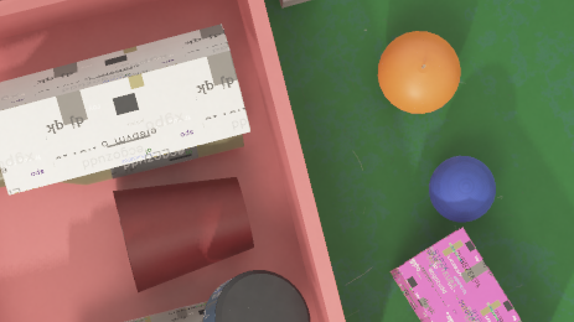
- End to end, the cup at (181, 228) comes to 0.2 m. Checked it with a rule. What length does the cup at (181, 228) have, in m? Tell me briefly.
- 0.2 m, as you mentioned.
